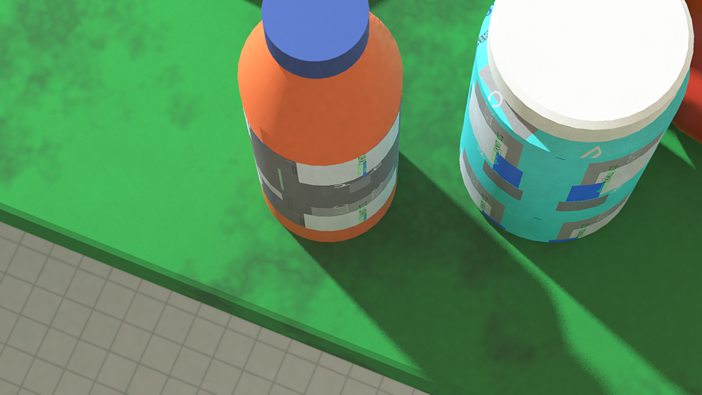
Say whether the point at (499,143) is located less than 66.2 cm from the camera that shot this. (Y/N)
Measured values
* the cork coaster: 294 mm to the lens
Y
